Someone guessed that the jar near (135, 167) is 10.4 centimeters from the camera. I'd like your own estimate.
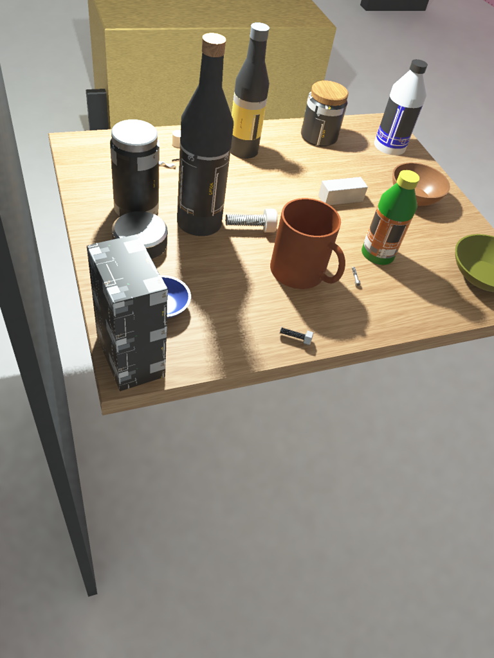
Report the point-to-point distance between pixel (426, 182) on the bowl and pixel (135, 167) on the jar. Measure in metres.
0.566
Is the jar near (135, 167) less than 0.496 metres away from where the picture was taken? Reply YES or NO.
NO
